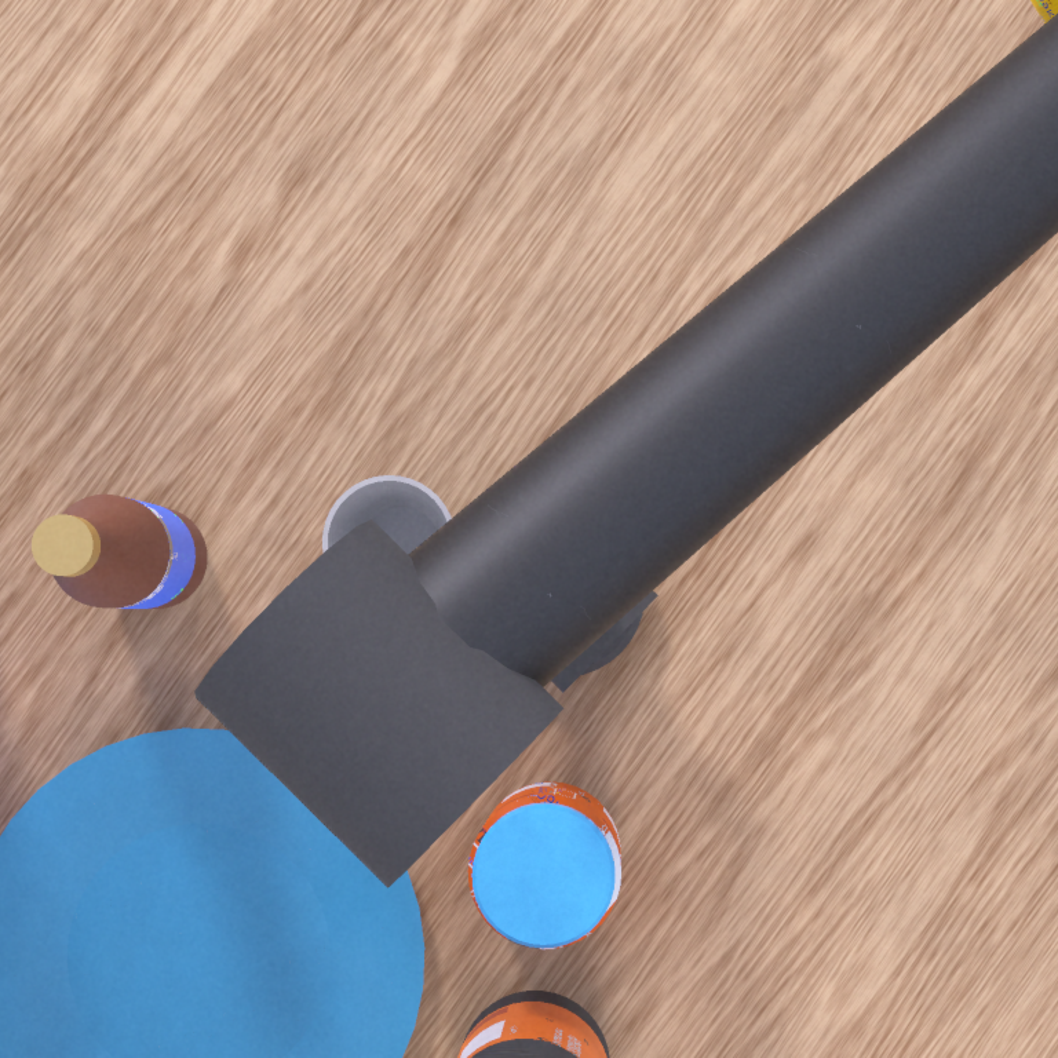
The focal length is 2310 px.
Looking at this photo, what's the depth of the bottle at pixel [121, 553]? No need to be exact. About 1.18 m
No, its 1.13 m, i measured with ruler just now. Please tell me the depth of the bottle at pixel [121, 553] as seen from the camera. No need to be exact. 1.13 m
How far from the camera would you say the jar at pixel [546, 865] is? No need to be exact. About 1.16 m
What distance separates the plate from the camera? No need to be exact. About 1.29 m
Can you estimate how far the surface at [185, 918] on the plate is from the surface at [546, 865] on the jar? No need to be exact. About 0.24 m
